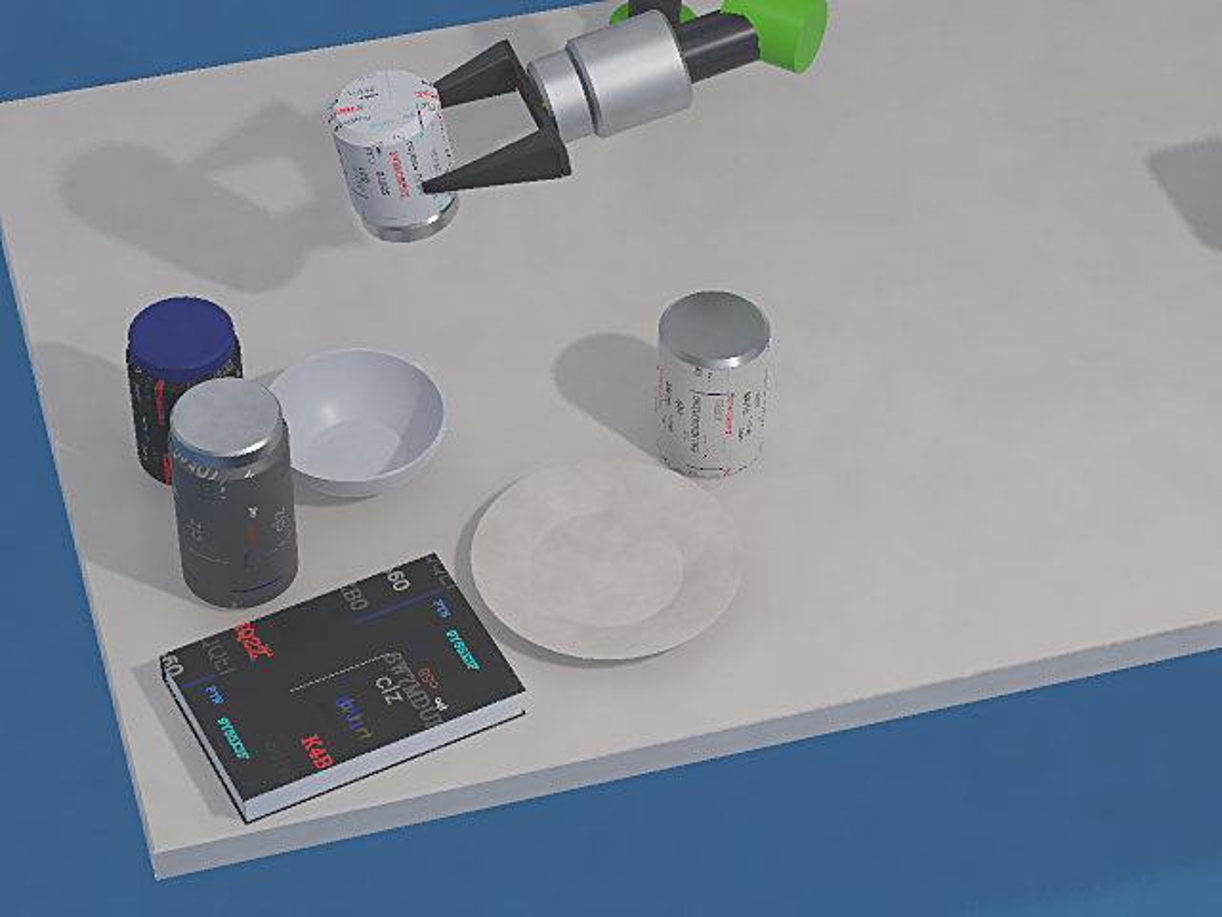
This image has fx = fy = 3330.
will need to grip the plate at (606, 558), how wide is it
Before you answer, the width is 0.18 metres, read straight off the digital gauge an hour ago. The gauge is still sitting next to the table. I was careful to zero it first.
0.18 metres

